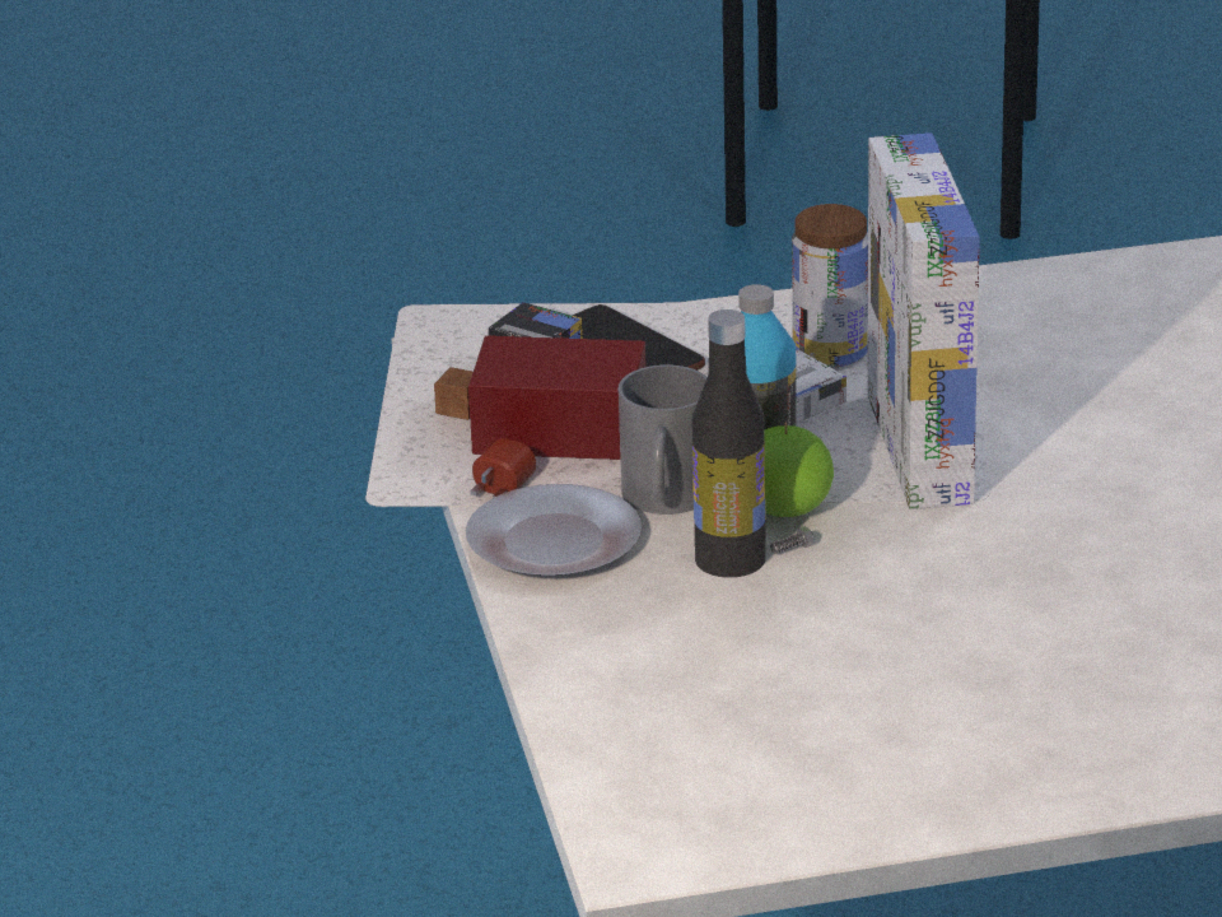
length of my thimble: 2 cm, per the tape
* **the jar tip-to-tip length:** 15 cm
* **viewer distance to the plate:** 326 cm
